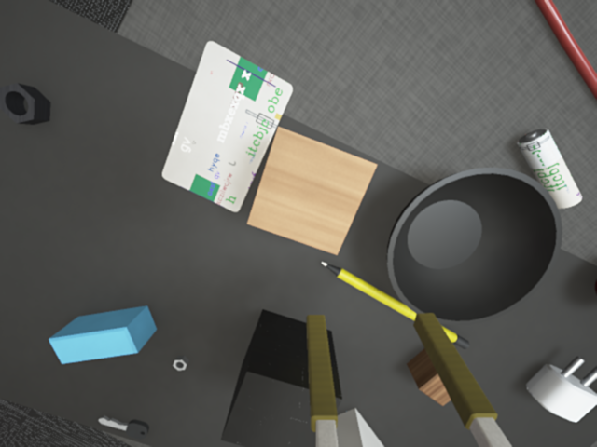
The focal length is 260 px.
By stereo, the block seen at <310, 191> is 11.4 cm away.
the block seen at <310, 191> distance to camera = 11.4 cm
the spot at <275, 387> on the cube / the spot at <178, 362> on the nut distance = 10.4 cm
